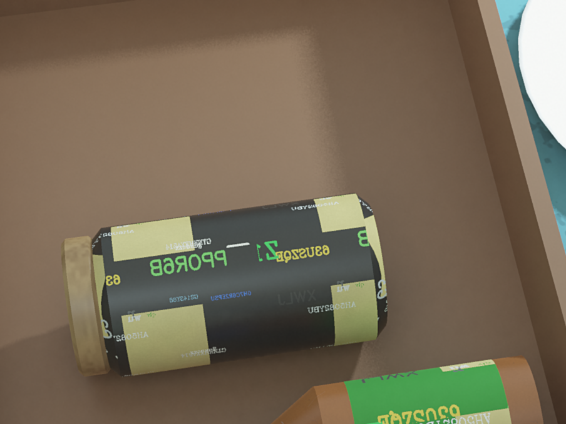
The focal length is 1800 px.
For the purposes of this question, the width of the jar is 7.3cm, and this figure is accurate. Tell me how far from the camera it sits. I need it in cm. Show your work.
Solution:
Physical size: about 7.3 cm (your figure)
Edges: (214, 212), (235, 359)
Size in pixels = sqrt((235 - 214)^2 + (359 - 212)^2) = 148 px
Distance from the camera = focal length * physical size / size in pixels = 1800 * 7.3 / 148 = 88.8 cm
